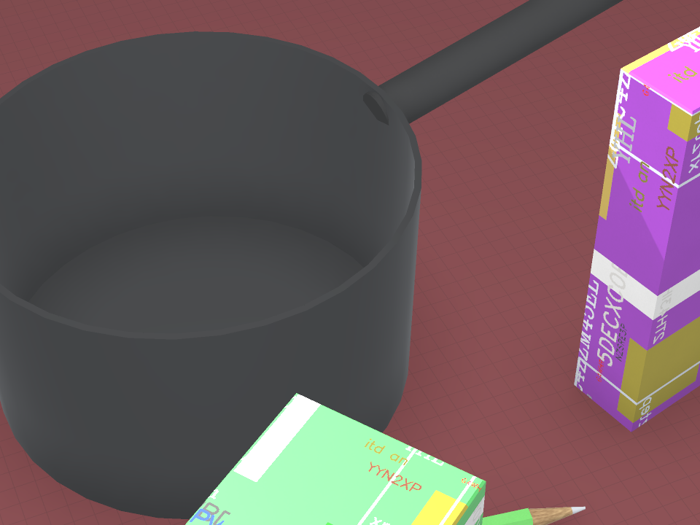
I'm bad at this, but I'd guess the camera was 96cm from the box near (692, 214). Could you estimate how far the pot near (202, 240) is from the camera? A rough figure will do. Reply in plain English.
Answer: Looks like 77cm.
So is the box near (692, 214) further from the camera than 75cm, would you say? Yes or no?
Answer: No.
